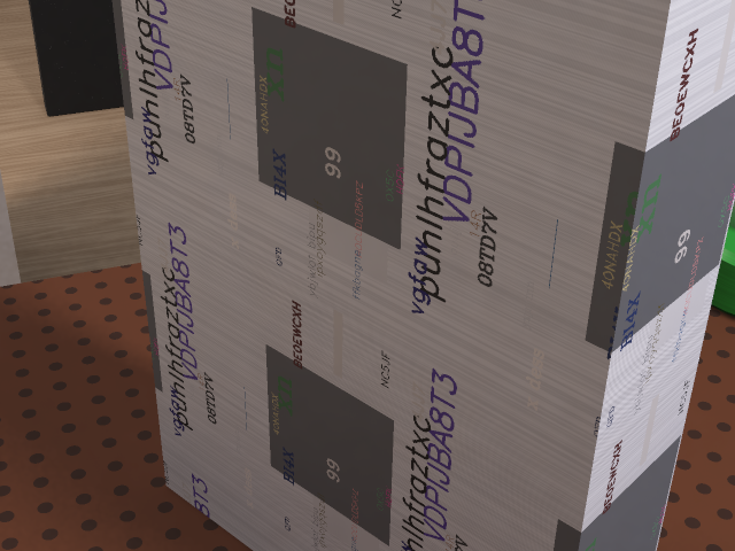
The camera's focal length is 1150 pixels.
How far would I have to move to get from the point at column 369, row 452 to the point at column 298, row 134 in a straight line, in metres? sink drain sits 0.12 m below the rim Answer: 0.106 m
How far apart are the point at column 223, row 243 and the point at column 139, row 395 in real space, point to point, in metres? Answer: 0.174 m
